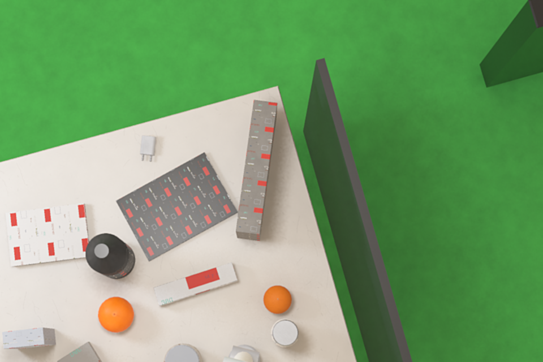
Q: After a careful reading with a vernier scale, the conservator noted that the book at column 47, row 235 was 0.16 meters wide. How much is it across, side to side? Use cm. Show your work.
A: Real span = 16.0 cm (as stated)
Answer: 16.0 cm
